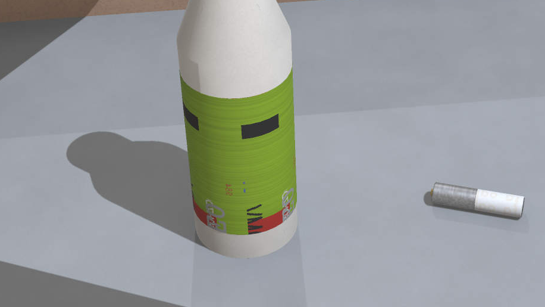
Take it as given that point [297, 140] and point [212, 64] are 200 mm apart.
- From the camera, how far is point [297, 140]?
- 908 mm
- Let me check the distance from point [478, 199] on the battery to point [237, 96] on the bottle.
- 199 mm
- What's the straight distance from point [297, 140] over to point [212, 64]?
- 200 mm
